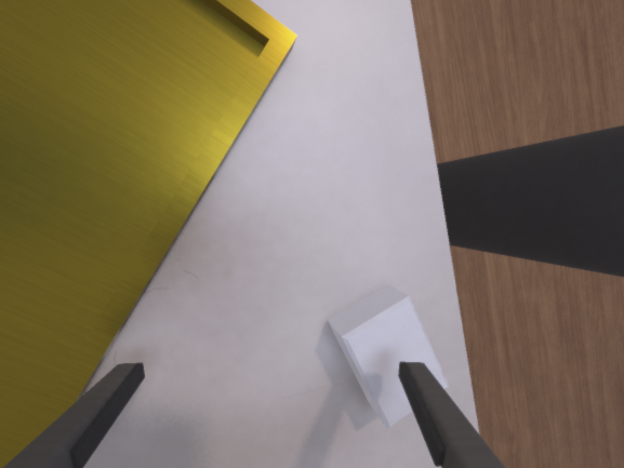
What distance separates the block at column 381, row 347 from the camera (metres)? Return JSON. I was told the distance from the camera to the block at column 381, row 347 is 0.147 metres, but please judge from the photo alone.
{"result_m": 0.12}

